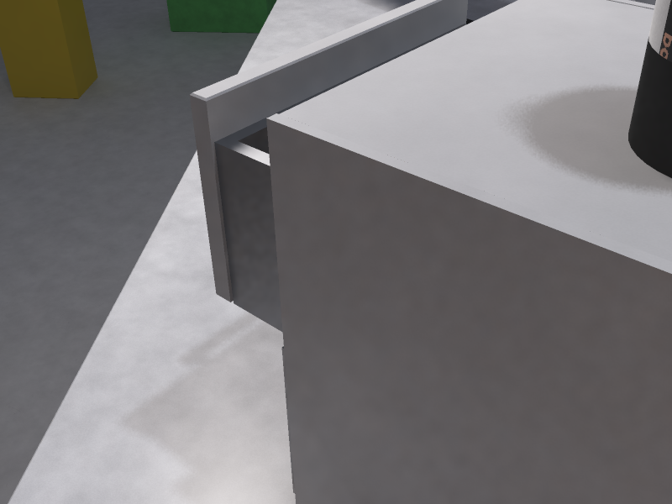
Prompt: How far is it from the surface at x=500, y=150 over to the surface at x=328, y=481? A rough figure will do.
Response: 22 cm.

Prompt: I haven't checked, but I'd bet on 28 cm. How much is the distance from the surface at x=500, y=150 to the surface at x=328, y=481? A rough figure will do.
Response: 22 cm.

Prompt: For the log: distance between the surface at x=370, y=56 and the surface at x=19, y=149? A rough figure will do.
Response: 256 cm.

